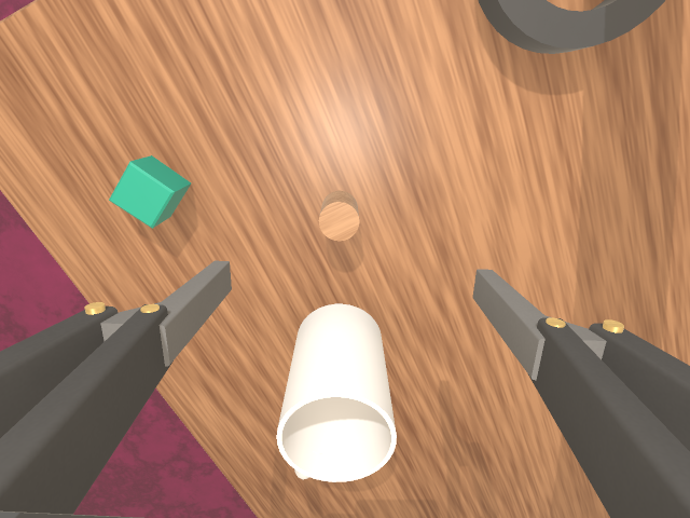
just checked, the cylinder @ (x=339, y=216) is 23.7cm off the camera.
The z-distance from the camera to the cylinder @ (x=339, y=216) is 23.7cm.
